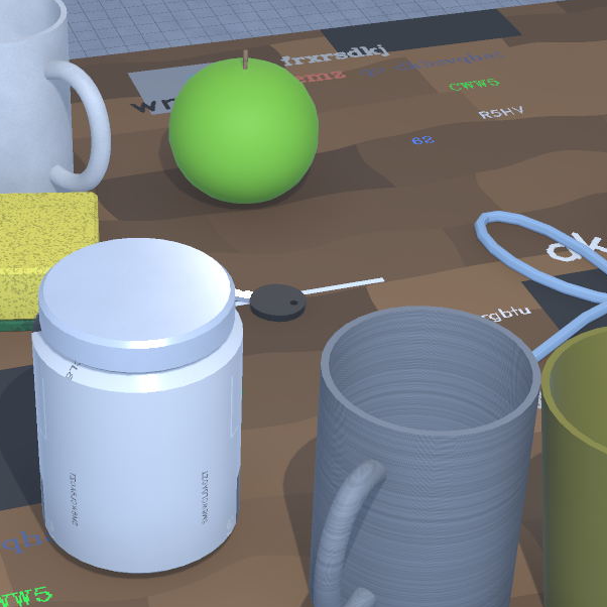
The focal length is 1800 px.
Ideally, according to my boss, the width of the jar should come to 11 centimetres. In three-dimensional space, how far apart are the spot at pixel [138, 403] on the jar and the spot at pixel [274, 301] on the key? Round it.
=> ~23 centimetres
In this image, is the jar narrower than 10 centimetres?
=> yes
